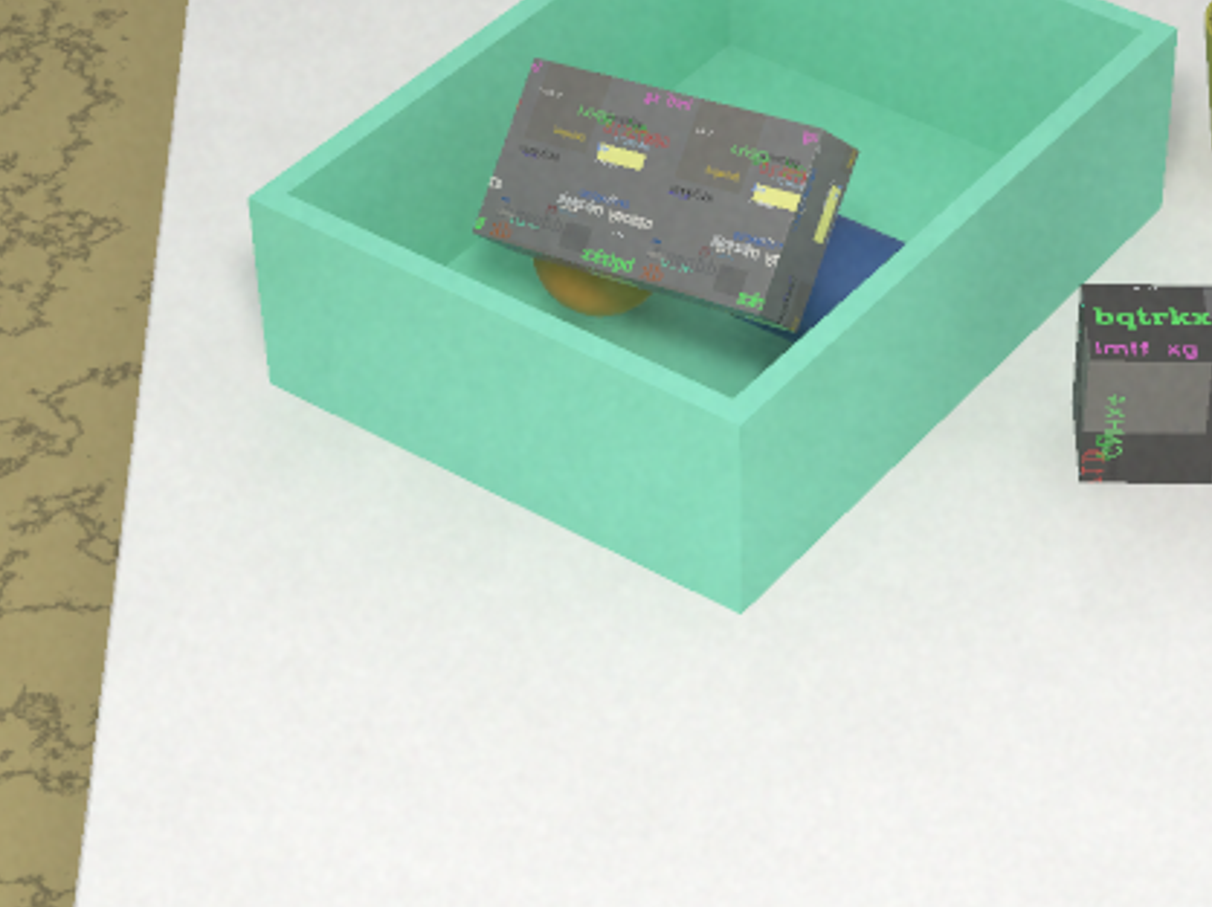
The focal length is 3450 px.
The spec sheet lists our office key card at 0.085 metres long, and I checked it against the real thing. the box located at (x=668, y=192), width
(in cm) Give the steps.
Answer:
Depth ~ 171.1 cm
Opposite edges: (638, 284), (692, 98)
Span in pixels = sqrt((692 - 638)**2 + (284 - 98)**2) = 194 px
Physical span = depth * span in pixels / focal length = 171.1 * 194 / 3450 = 9.6 cm
